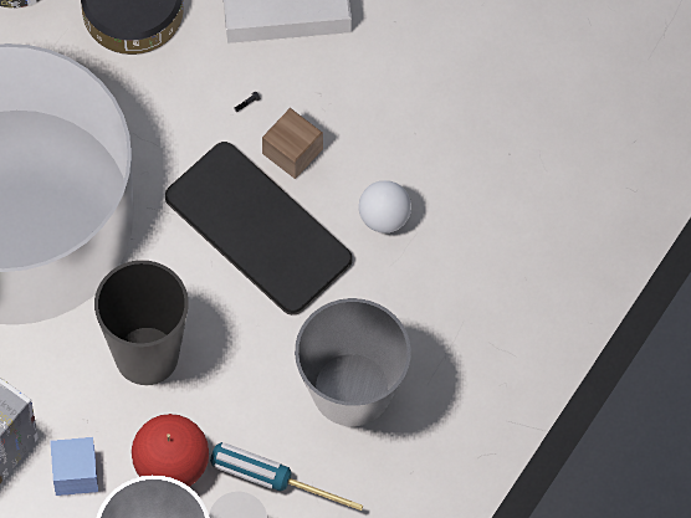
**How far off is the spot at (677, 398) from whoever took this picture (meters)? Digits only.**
2.81

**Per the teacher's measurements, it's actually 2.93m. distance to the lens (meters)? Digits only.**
2.93

